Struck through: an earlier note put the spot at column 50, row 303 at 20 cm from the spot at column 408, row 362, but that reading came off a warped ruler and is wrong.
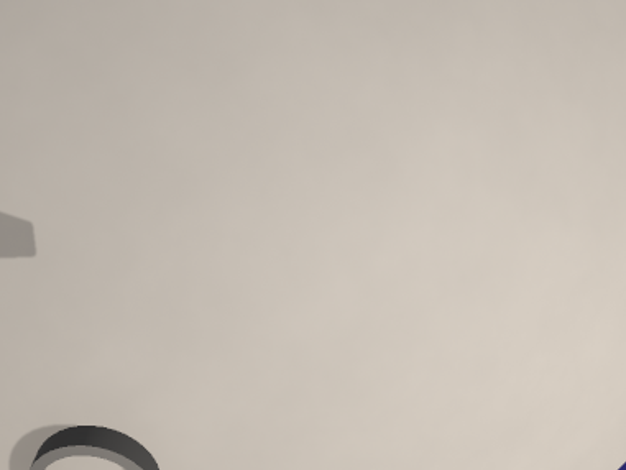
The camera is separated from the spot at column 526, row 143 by 32 cm.
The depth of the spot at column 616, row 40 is 33 cm.
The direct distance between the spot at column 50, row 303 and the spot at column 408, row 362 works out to 23 cm.
